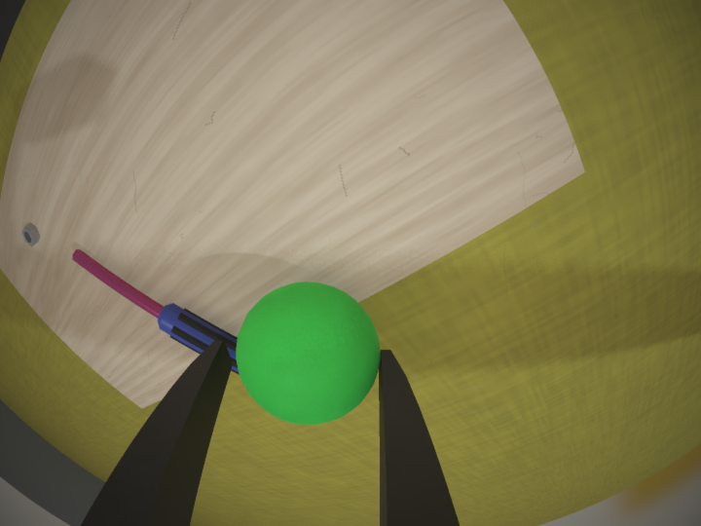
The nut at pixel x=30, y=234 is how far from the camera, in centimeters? Around 12.9 cm
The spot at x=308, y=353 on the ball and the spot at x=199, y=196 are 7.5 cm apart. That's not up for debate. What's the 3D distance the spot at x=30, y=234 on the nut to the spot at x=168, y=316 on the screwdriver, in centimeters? Around 11.6 cm
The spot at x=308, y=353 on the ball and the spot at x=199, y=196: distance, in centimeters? 7.5 cm
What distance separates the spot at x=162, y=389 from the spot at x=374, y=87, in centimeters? Around 23.9 cm
